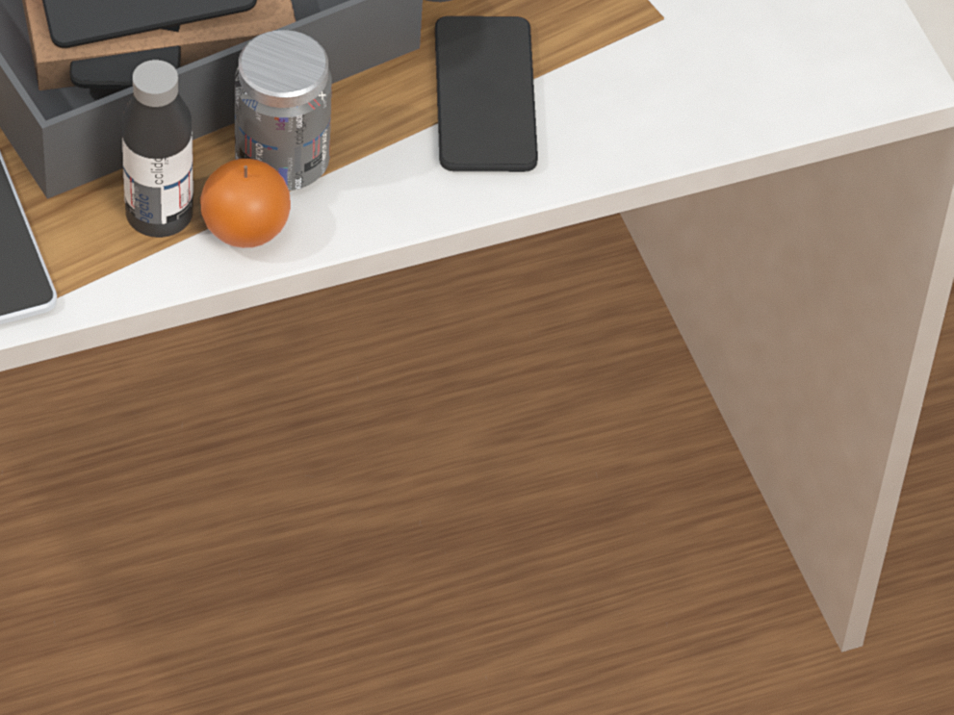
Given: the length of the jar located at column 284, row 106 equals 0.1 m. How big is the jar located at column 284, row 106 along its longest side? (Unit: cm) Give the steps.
Real size ≈ 10.0 cm (your figure)
No estimate is needed, so the answer is 10.0 cm.
